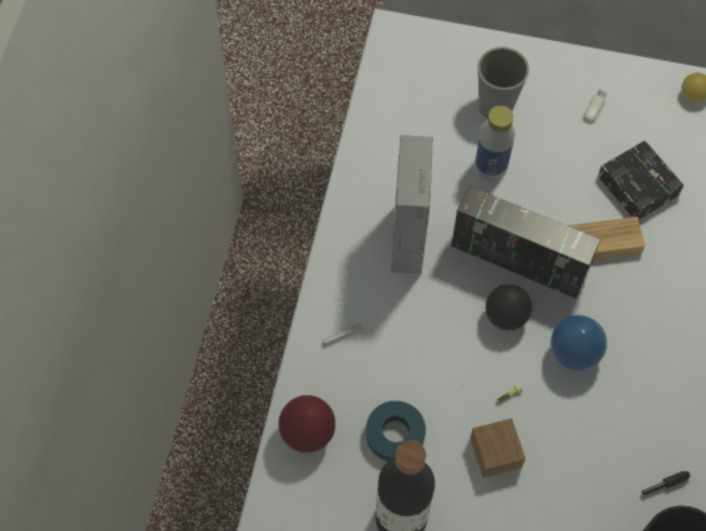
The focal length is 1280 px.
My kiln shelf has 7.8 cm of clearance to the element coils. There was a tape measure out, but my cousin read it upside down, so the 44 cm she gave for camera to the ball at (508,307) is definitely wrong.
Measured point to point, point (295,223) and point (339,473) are 94 cm apart.
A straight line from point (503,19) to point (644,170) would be 43 cm long.
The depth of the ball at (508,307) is 152 cm.
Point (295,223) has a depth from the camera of 237 cm.
